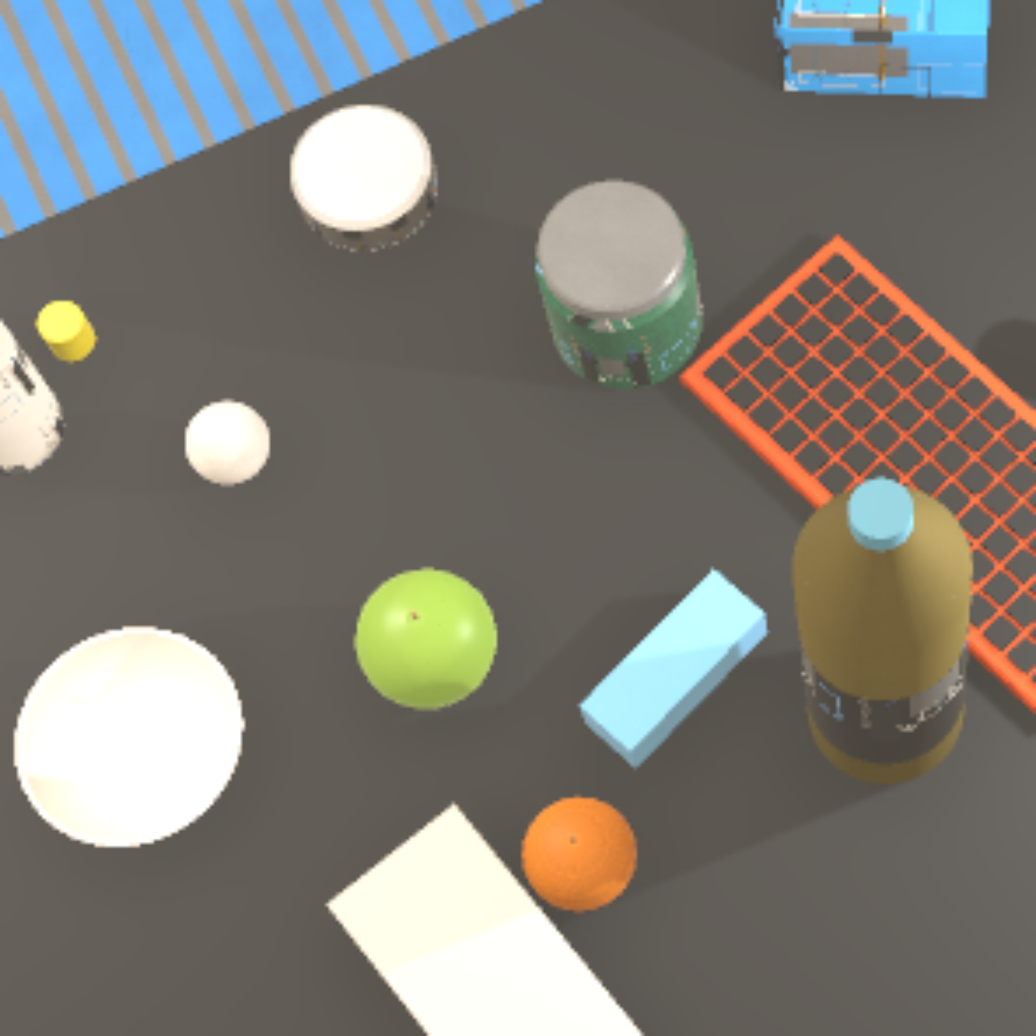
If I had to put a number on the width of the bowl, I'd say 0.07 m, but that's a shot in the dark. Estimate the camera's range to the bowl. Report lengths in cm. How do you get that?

Real span: about 12.2 cm
Endpoints: (19, 736), (239, 736)
Span in the image = 239 - 19 = 220 px
Focal length: about 2810 px
Distance from the camera = focal length * real span / span in the image = 2810 * 12.2 / 220 = 155.8 cm
